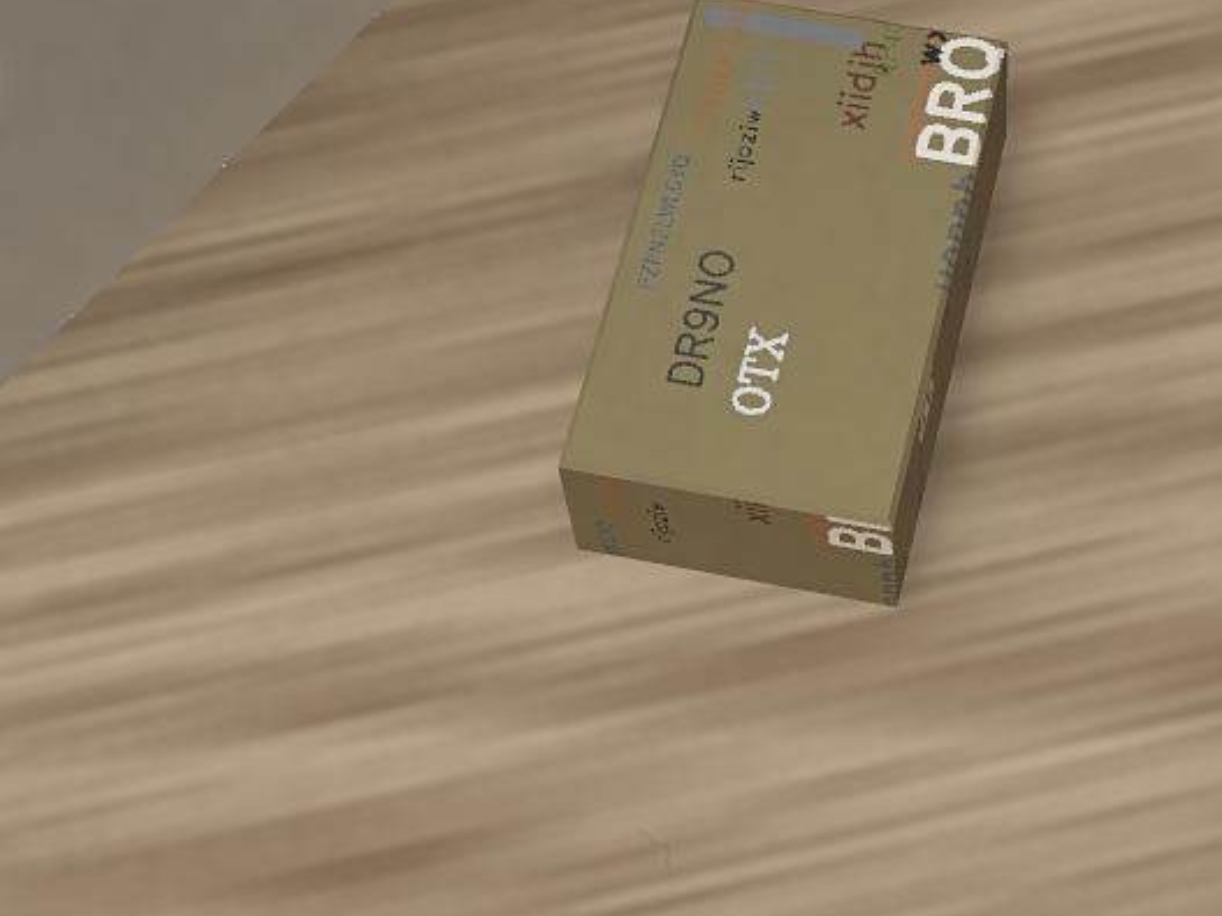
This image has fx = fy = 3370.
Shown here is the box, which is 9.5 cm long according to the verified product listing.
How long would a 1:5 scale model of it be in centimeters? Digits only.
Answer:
1.9
